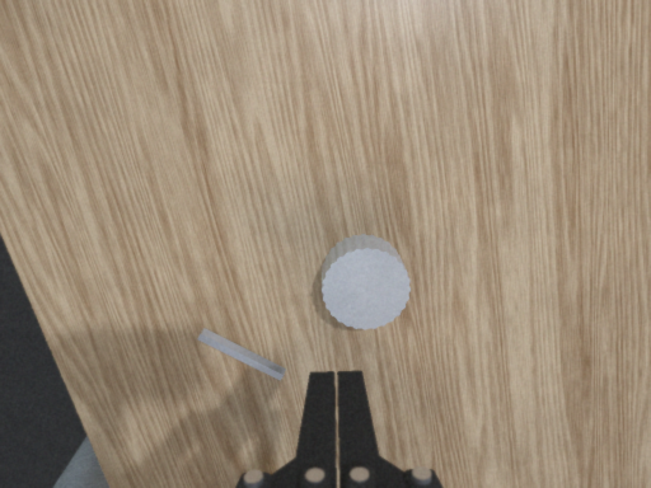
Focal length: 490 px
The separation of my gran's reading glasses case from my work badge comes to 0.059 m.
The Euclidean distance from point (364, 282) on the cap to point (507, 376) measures 0.14 m.
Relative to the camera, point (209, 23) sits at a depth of 0.27 m.
